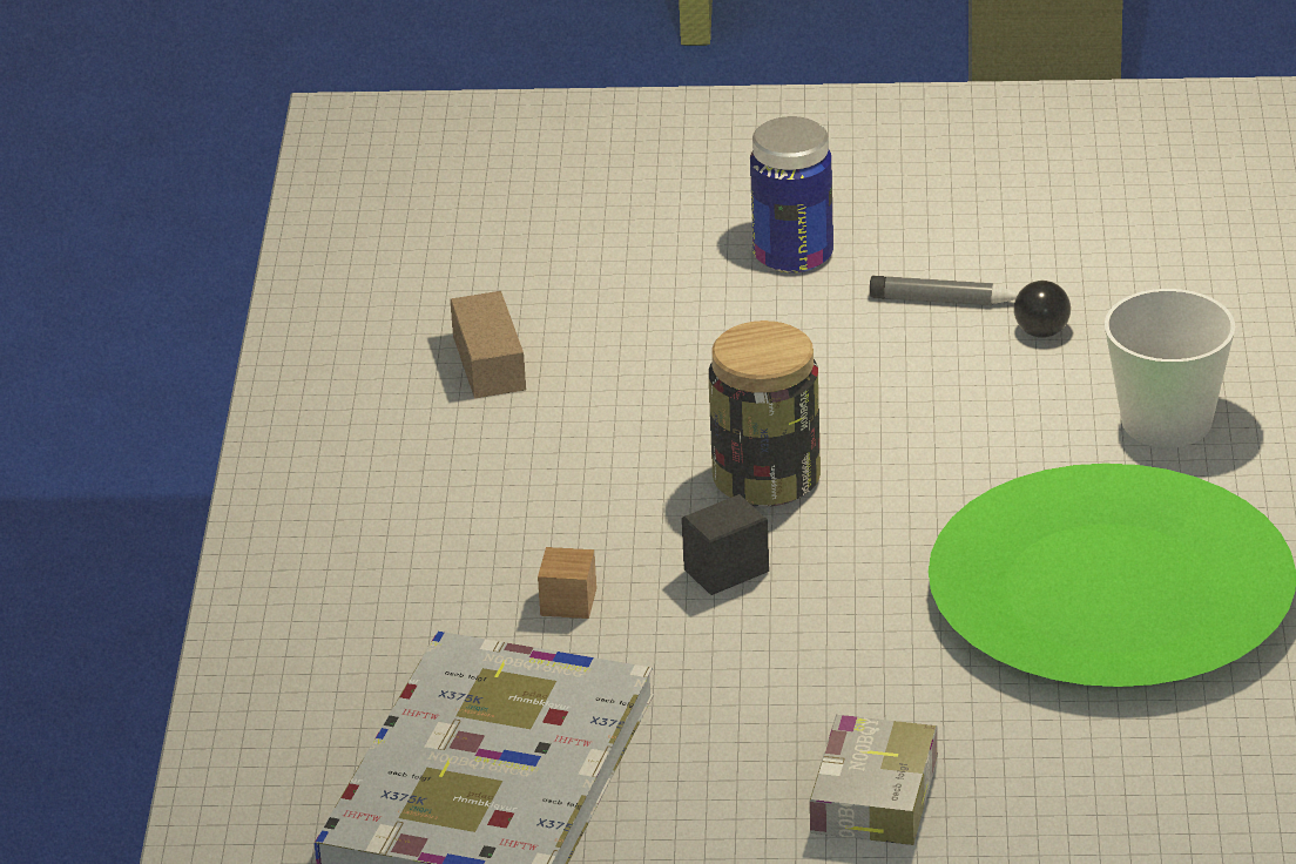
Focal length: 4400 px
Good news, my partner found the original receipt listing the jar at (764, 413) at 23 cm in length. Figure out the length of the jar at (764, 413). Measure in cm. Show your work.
Physical size = 23.0 cm (your figure)
No estimate is needed, so the answer is 23.0 cm.
